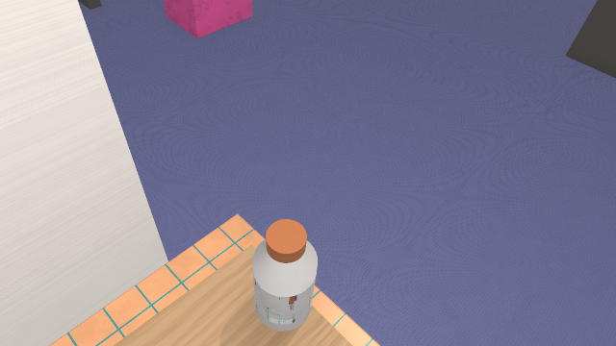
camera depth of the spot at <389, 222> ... 152.6 cm
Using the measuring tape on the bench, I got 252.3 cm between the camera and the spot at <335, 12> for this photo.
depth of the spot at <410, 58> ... 224.9 cm
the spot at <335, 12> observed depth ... 252.3 cm
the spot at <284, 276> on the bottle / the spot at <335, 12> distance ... 243.7 cm
